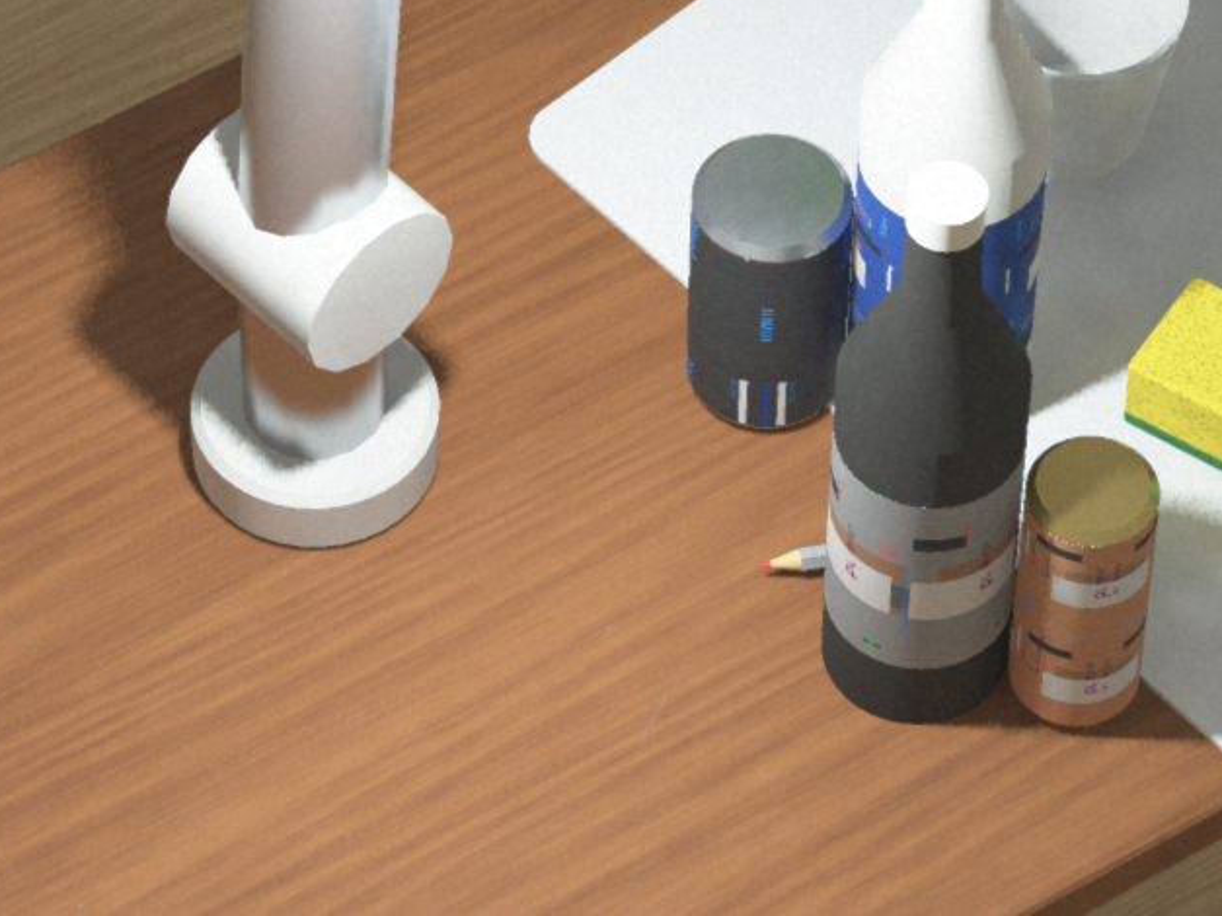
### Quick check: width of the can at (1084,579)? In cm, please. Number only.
5

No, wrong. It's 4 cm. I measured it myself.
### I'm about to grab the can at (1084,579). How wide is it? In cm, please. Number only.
4

